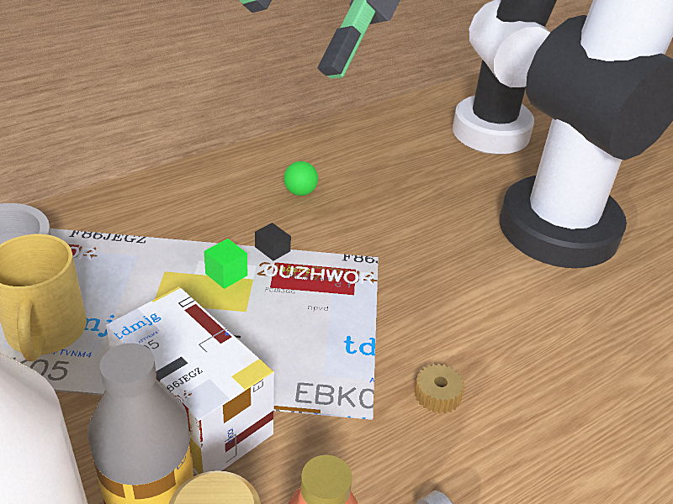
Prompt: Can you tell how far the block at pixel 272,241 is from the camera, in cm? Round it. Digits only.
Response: 77

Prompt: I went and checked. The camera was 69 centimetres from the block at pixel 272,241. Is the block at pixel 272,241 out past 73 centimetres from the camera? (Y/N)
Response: N.

